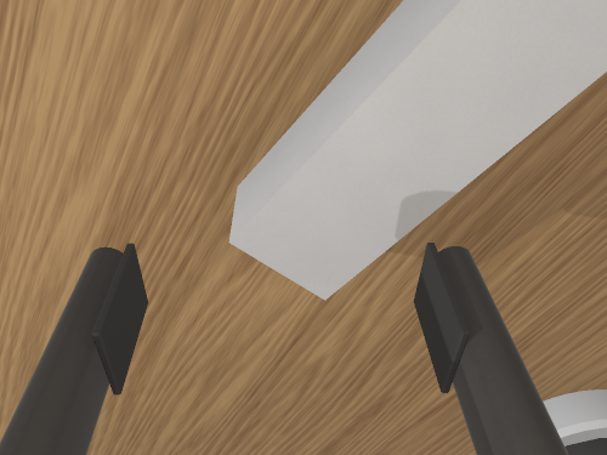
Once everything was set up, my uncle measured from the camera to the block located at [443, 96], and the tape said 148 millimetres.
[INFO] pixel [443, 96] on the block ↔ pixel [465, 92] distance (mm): 6
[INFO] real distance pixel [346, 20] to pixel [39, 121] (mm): 126
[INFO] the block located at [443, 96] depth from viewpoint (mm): 148
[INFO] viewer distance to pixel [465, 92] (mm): 148
